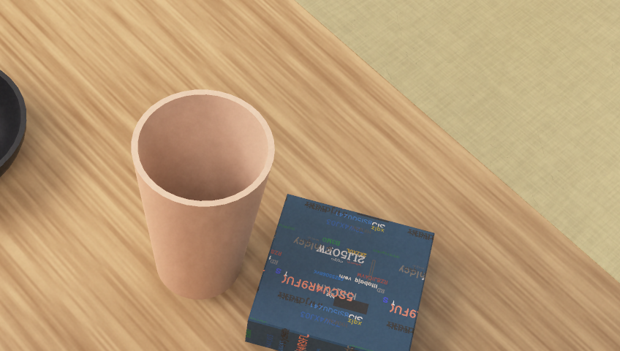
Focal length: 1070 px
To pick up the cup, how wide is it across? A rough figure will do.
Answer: 6cm.
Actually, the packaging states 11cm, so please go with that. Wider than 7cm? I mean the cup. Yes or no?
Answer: Yes.
